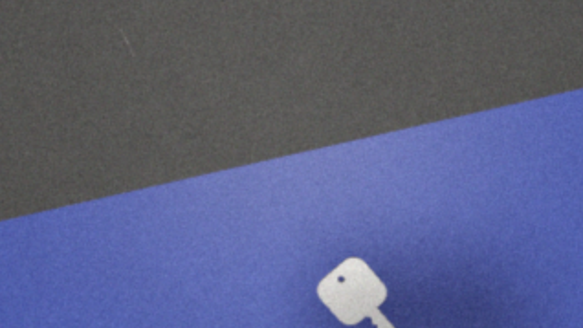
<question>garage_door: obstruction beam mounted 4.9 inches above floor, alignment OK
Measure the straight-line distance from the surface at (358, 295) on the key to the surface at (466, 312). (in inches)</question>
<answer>2.2 inches.</answer>
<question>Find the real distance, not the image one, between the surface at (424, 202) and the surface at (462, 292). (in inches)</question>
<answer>1.9 inches.</answer>
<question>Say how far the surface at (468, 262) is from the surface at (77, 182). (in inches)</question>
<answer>7.6 inches.</answer>
